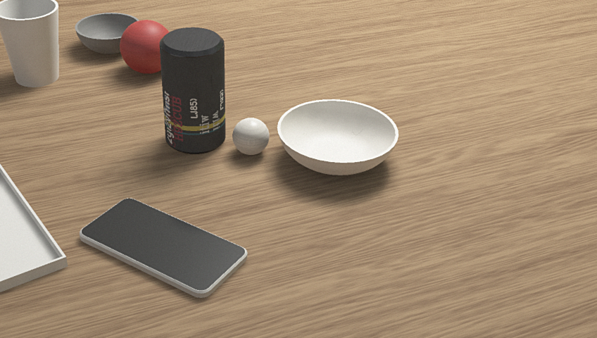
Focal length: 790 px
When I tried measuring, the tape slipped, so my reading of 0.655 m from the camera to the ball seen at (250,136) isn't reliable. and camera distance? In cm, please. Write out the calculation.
Actual size ≈ 3.9 cm
Edge pixels: (237, 123), (263, 149)
Size in the image = sqrt((263 - 237)^2 + (149 - 123)^2) = 37 px
Depth = focal length * actual size / size in the image = 790 * 3.9 / 37 = 83.3 cm
